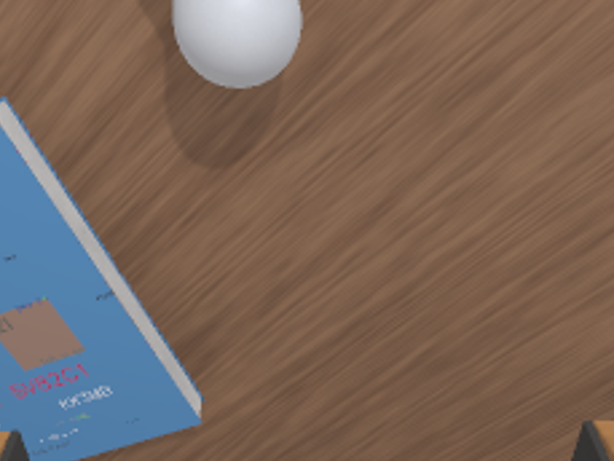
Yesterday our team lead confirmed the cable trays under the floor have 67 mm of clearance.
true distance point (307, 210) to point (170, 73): 107 mm.
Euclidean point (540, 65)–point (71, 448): 383 mm.
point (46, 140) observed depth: 394 mm.
